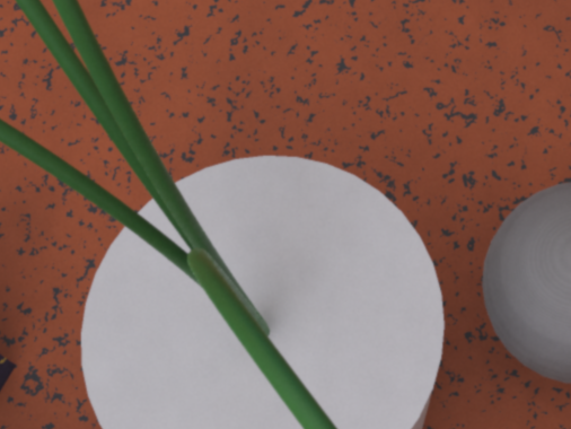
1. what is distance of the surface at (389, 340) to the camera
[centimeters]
46
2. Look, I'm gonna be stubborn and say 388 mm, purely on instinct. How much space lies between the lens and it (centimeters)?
46
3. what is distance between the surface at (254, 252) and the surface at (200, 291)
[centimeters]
1.7
